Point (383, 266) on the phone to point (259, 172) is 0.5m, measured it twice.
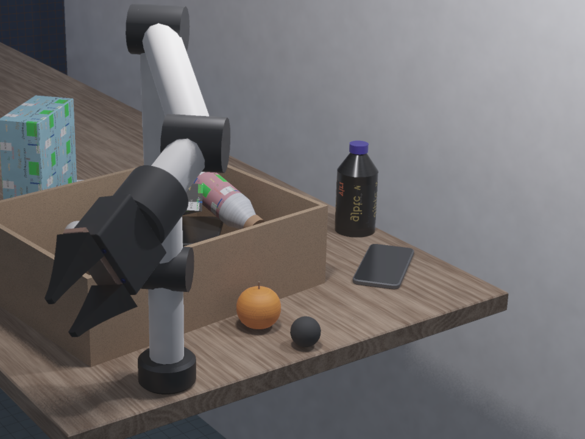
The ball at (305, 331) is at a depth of 1.62m.
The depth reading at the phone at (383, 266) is 1.88m.
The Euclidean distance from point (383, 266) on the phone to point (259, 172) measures 0.5m.
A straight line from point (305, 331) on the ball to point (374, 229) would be 0.45m long.
